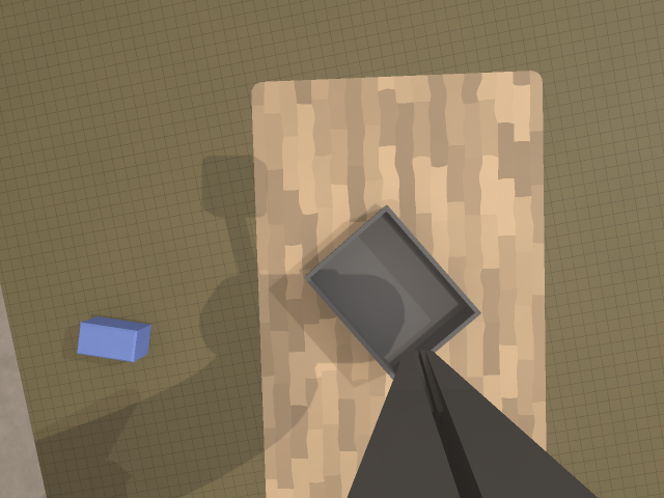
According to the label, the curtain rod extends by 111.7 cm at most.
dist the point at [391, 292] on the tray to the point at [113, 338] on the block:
21.3 cm
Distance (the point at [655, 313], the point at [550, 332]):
8.2 cm
